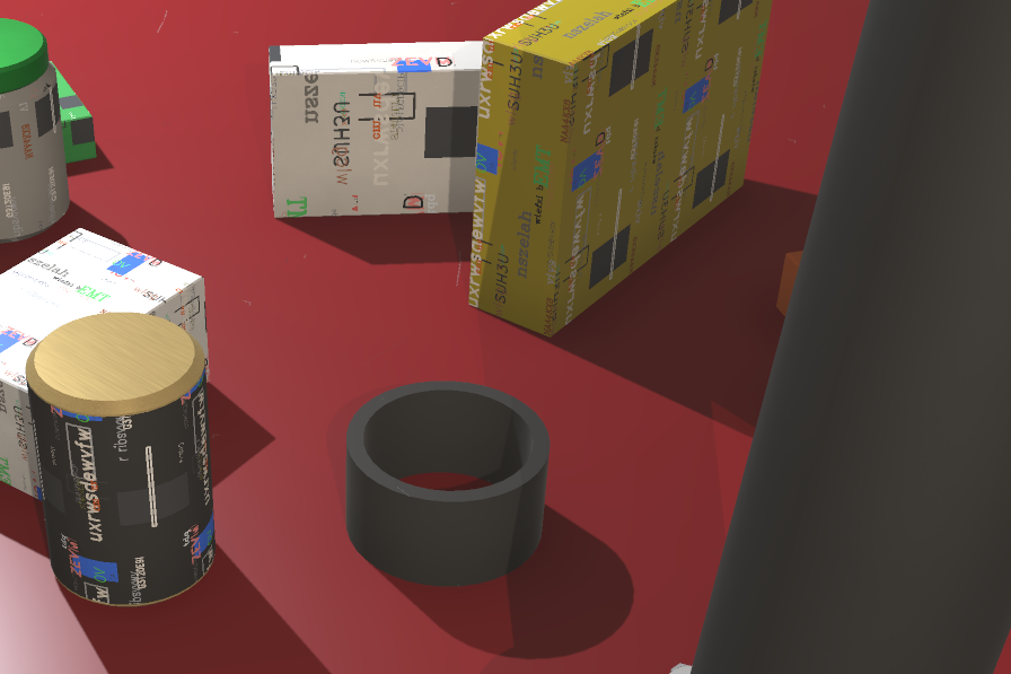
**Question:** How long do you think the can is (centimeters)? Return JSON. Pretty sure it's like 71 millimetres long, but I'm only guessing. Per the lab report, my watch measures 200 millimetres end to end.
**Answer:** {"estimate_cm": 12.6}

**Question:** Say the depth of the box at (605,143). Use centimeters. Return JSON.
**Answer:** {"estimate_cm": 90.7}

